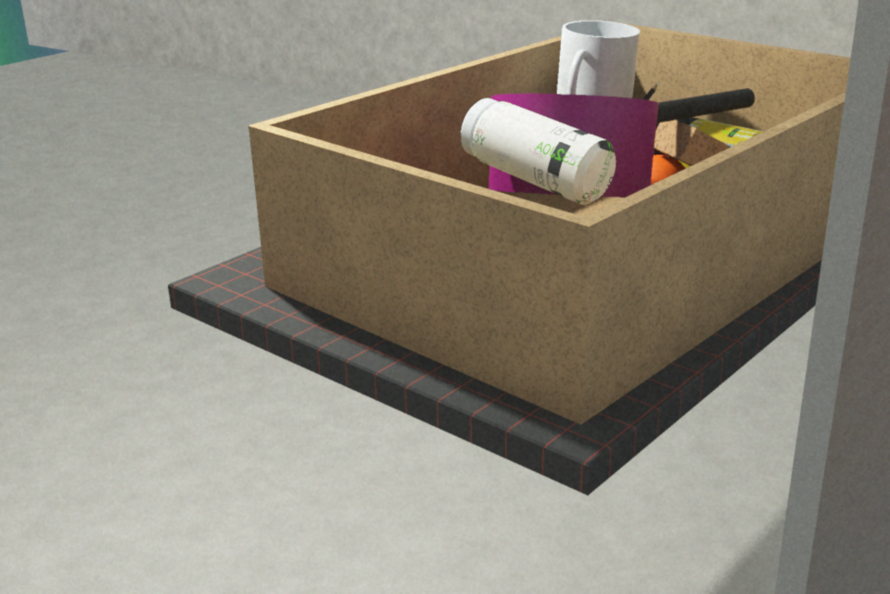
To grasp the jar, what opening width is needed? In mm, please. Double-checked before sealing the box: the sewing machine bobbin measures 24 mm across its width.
Approx. 59 mm.
